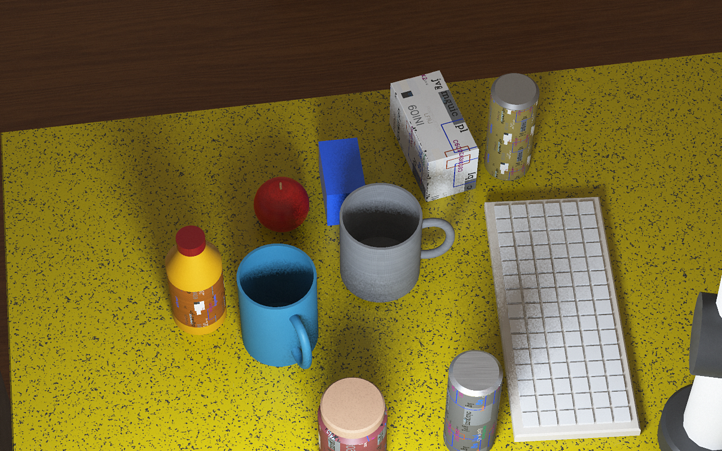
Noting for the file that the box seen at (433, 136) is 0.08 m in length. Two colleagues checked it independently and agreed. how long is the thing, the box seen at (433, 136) 0.08 m
